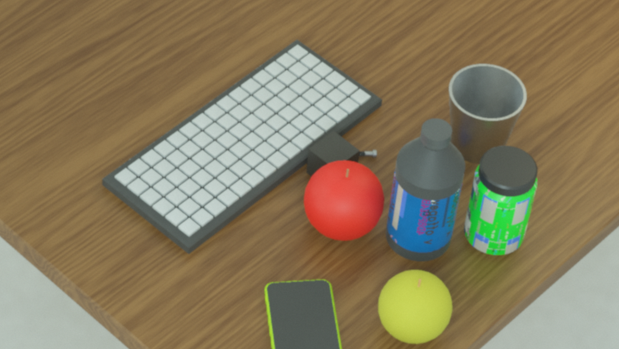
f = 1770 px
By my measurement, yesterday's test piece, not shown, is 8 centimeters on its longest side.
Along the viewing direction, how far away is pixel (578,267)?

264 centimeters

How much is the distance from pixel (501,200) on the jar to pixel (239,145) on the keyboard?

30 centimeters

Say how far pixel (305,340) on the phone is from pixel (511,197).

25 centimeters

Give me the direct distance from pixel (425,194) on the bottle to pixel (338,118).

22 centimeters

